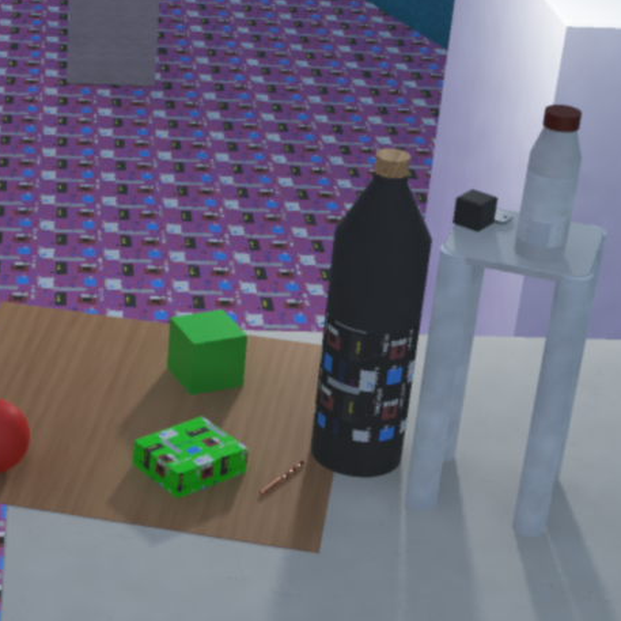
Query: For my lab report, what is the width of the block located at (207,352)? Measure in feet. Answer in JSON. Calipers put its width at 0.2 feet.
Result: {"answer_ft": 0.2}
